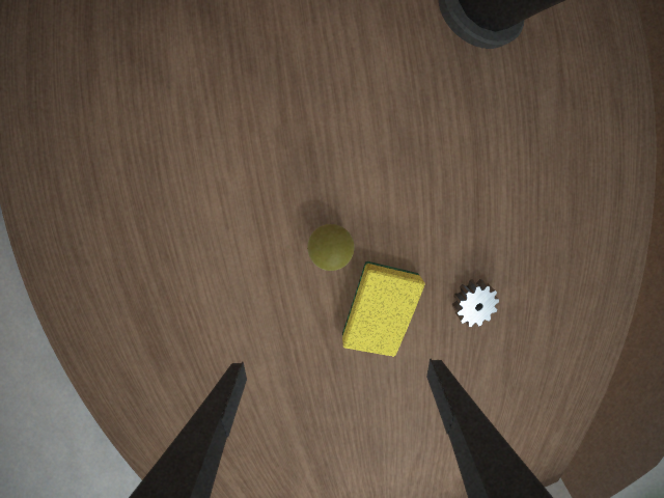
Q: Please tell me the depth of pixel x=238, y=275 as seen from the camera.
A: About 12.9in.
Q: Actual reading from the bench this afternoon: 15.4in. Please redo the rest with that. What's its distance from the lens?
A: 15.4in.
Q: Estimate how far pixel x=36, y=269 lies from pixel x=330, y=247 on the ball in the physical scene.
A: About 19.5in.
